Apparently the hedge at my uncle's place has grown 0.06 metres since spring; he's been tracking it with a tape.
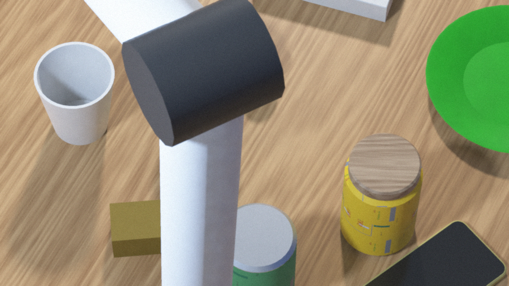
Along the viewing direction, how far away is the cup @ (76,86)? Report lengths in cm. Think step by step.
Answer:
Real size ≈ 7.5 cm
Edge pixels: (45, 107), (114, 76)
Size in pixels = √((114 − 45)² + (107 − 76)²) = 76 px
Focal length ≈ 1790 px
Distance from the camera = focal length × real size ÷ size in pixels = 1790 × 7.5 ÷ 76 = 176.6 cm
